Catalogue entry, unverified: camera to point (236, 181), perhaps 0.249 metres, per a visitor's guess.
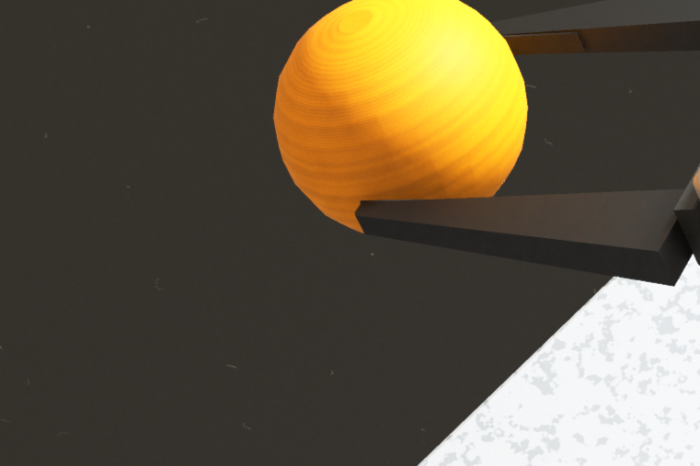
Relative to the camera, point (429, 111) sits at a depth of 0.976 metres.
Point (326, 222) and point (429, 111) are 1.538 metres apart.
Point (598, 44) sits 1.009 metres from the camera.
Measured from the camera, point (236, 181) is 2.541 metres away.
